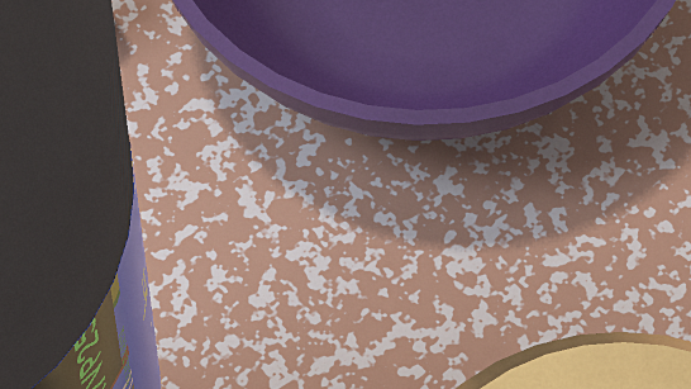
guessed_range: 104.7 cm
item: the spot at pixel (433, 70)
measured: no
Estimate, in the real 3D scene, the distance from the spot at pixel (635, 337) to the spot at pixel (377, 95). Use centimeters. 8.2 cm
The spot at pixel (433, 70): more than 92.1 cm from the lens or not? no
